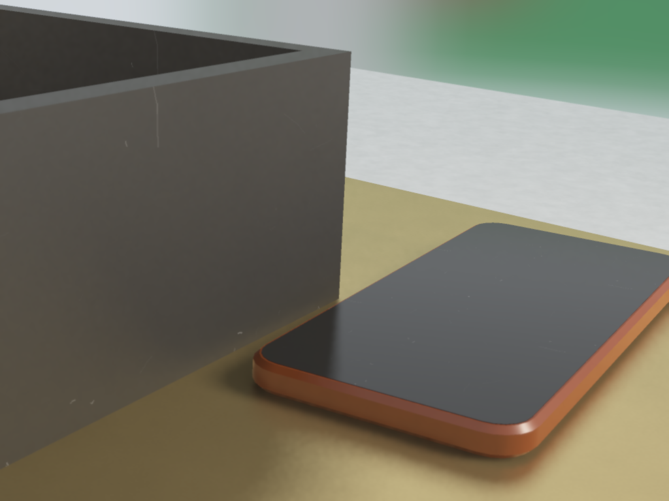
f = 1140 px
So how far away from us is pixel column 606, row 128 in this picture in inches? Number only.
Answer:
179
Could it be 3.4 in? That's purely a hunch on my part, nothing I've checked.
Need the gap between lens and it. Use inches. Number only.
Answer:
179
